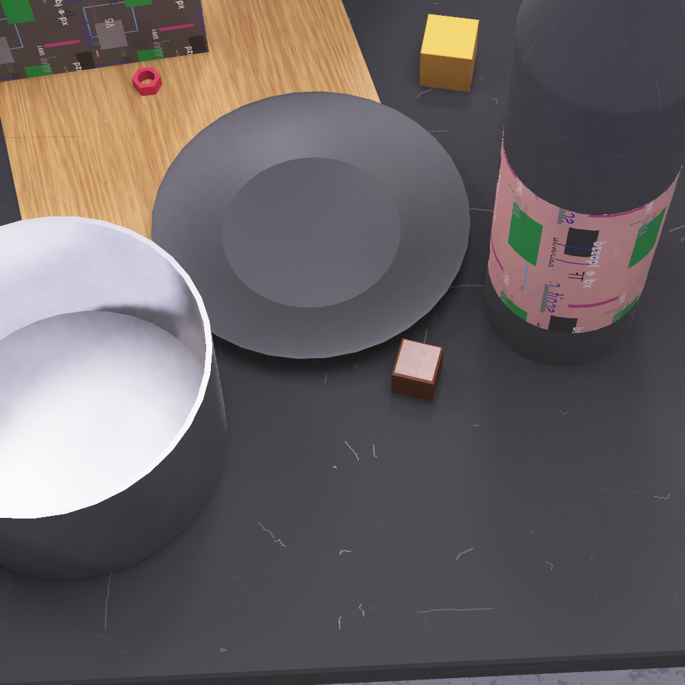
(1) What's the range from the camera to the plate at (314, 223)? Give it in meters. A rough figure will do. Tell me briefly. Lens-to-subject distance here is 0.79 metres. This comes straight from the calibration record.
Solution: 0.79 metres, as you mentioned.
